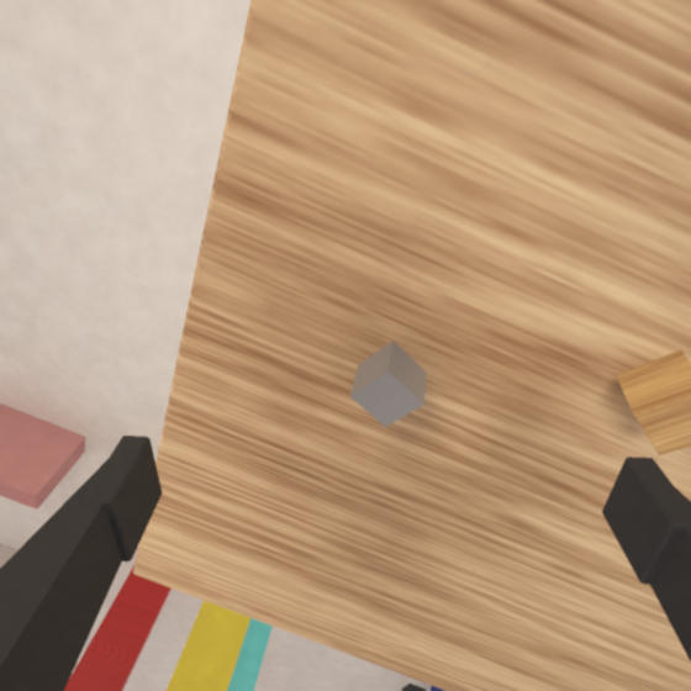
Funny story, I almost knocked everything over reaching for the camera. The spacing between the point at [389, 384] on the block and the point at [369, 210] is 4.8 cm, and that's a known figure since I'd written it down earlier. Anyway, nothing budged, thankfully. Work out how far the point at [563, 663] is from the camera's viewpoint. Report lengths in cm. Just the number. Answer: 23.8
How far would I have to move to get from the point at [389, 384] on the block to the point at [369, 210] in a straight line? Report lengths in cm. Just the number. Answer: 4.8
